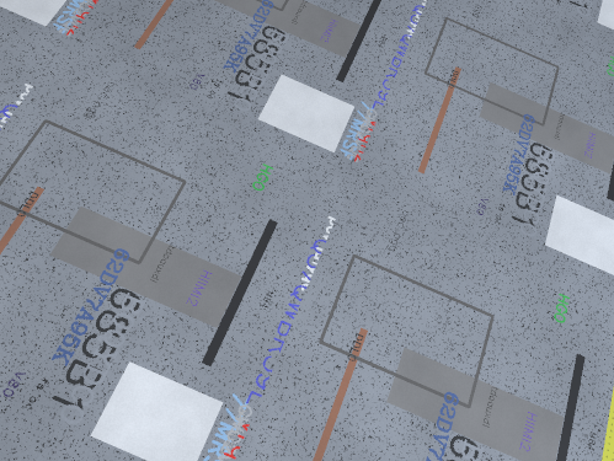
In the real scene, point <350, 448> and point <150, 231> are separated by 15.3 centimeters, point to point.
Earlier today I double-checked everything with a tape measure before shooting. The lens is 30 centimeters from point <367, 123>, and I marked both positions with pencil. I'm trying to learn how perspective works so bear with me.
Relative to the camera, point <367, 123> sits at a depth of 30 centimeters.
